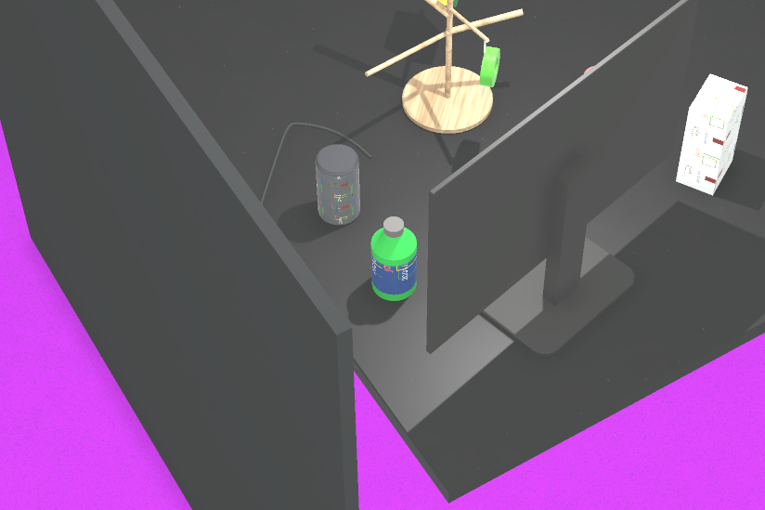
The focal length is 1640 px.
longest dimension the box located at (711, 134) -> 0.19 meters.
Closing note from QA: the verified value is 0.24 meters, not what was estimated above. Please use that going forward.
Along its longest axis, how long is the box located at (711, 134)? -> 0.24 meters.
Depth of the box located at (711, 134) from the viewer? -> It's 3.23 meters away.
